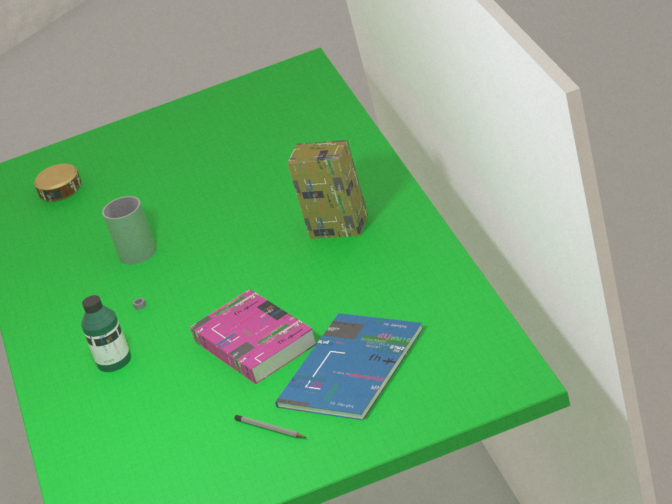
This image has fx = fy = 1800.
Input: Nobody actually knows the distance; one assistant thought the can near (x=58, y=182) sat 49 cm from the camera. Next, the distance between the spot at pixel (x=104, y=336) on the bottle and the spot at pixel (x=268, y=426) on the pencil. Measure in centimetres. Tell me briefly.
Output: roughly 35 cm
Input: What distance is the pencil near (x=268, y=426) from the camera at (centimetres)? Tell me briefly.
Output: It's 267 cm away.
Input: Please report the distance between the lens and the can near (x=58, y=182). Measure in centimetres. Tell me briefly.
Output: Its depth is about 336 cm.
